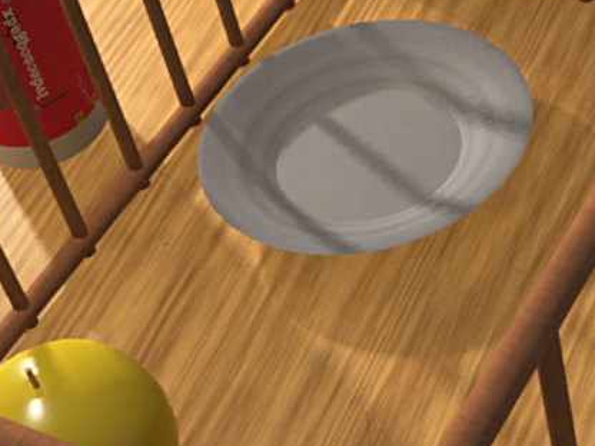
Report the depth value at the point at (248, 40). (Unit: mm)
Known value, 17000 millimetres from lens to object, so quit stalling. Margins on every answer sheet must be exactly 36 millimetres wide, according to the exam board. About 817 millimetres, going by the photo. Is 17000 millimetres a typo?
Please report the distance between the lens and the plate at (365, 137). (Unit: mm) 760 millimetres.
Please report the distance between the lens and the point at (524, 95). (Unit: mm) 733 millimetres.
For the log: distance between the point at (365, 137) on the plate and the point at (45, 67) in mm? 154 millimetres.
